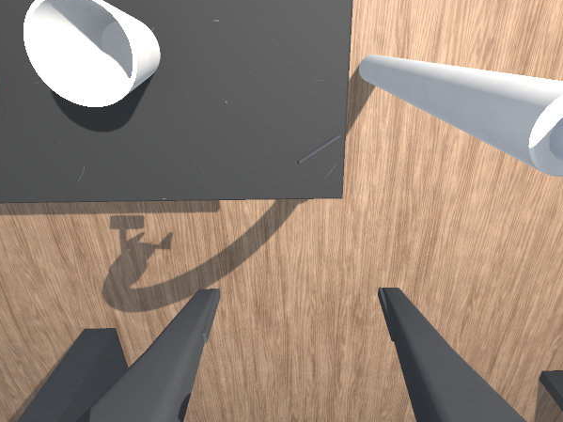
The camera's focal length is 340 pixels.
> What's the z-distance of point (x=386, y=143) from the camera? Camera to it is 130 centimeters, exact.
130 centimeters
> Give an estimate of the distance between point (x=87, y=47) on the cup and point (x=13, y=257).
169.6 centimeters
